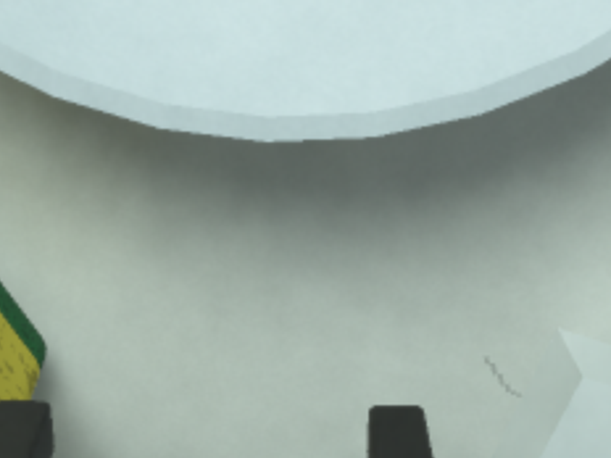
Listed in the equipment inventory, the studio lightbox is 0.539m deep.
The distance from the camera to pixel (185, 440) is 0.191m.
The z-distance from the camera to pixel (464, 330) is 0.185m.
